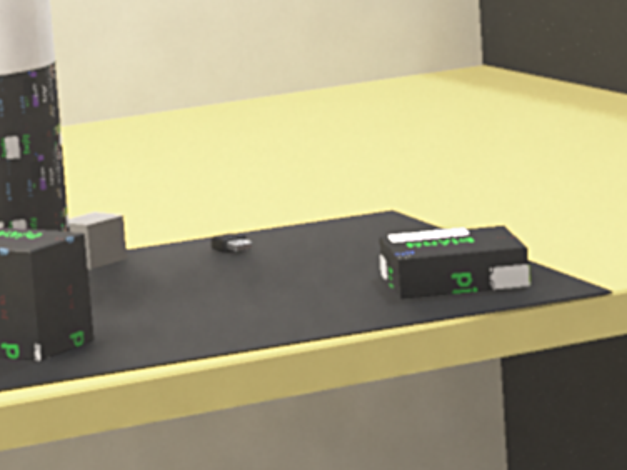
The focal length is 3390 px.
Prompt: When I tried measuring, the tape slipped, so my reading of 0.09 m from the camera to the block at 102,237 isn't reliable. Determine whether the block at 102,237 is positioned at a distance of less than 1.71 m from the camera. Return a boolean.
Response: False

